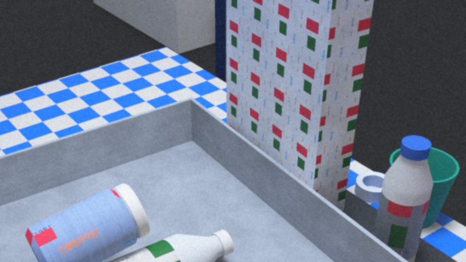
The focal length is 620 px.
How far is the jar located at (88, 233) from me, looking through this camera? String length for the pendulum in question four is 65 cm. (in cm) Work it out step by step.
Actual size ≈ 11.9 cm
Endpoints: (36, 259), (142, 206)
Size in pixels = √((142 - 36)² + (259 - 206)²) = 119 px
Distance from the camera = focal length × actual size / size in pixels = 620 × 11.9 / 119 = 62.0 cm
